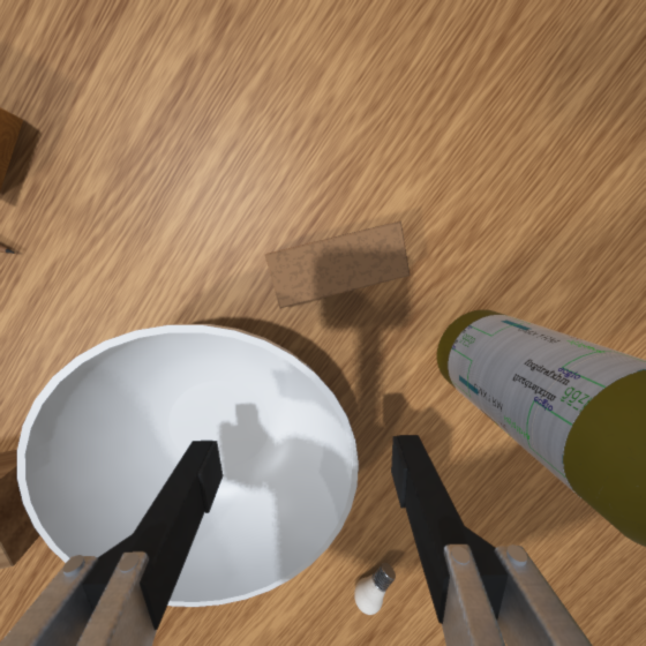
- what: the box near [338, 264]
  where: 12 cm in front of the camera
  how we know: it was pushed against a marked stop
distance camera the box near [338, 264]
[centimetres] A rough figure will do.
12 cm.
